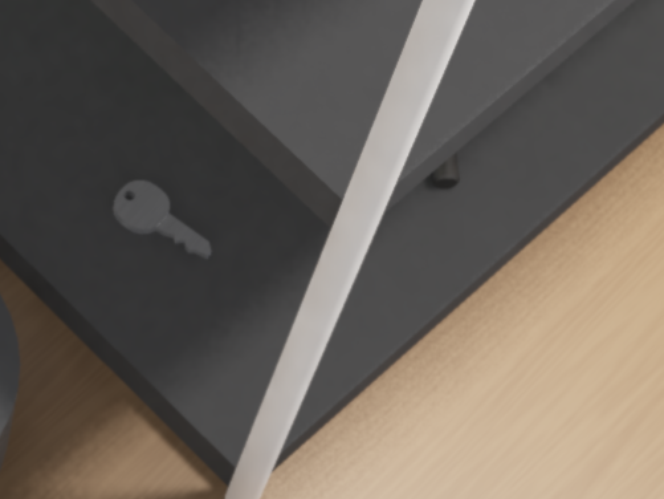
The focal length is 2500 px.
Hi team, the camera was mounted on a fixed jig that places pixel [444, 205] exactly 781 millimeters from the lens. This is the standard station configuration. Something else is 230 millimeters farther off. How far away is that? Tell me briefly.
That comes to 1011 millimeters.
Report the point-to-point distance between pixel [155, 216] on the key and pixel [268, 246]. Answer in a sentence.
The distance from pixel [155, 216] on the key to pixel [268, 246] is 36 millimeters.
